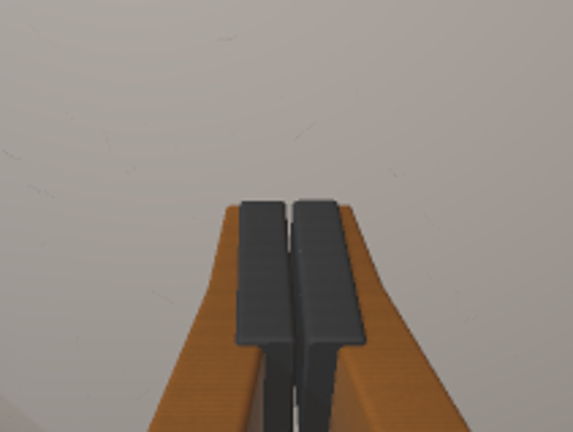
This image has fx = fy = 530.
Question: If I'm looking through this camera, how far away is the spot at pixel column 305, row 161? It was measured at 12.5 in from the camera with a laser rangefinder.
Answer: 12.5 in

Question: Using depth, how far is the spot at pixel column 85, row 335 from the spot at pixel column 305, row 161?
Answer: approximately 8.2 in

